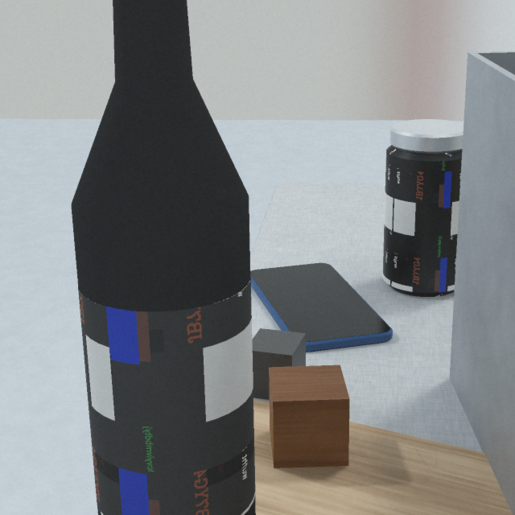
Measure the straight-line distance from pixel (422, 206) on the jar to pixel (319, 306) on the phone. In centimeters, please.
11.5 cm.
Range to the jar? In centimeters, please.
75.9 cm.
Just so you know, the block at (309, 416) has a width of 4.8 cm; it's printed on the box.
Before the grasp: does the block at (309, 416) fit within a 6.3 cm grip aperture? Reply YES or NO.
YES.
